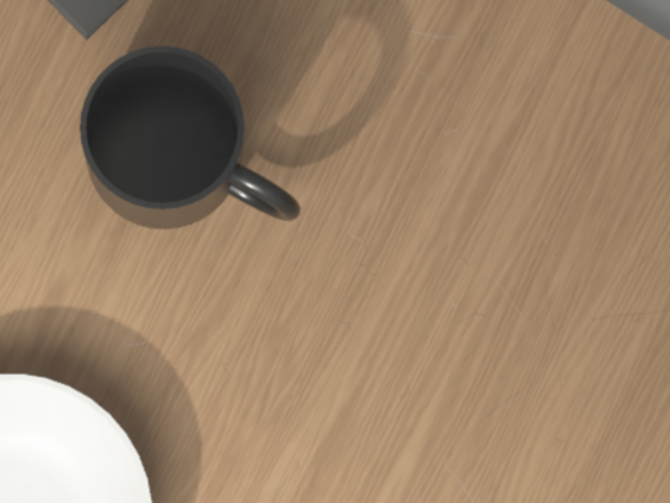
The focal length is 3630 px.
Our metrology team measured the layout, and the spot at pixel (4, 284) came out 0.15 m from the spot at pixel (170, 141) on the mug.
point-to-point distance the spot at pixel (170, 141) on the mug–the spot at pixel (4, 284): 0.15 m
